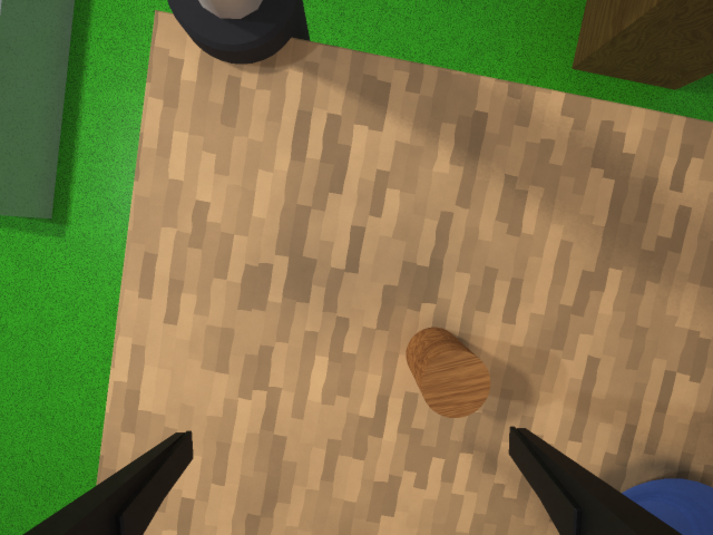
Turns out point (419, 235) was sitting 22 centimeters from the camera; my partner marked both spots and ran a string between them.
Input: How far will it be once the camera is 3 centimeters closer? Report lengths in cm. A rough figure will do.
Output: 19 centimeters.
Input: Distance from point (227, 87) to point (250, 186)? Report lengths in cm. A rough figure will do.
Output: 6 centimeters.
